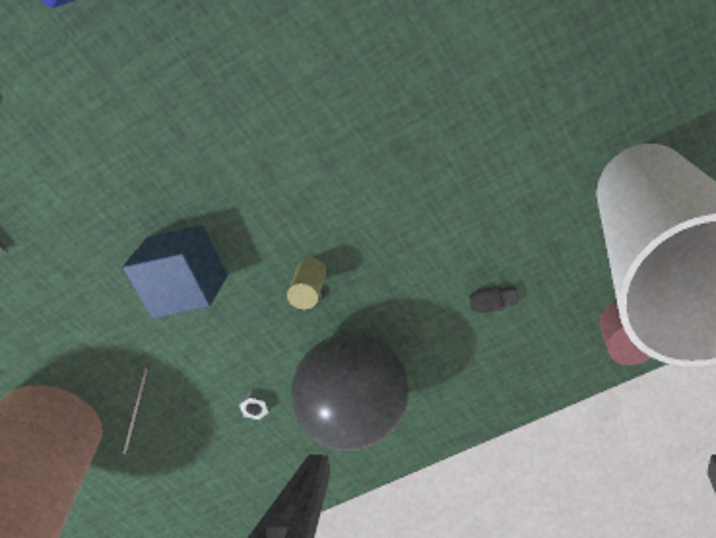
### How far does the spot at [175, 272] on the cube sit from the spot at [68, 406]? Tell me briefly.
Roughly 14.6 cm in a straight line.

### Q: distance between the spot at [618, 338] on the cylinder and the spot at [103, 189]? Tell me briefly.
It comes to 29.1 cm.

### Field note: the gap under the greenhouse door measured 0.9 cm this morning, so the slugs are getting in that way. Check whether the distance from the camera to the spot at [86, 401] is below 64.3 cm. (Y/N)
Y

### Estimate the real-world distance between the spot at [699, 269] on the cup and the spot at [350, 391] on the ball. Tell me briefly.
Somewhere around 19 cm.

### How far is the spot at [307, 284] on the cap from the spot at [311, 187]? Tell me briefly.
Close to 5.2 cm.

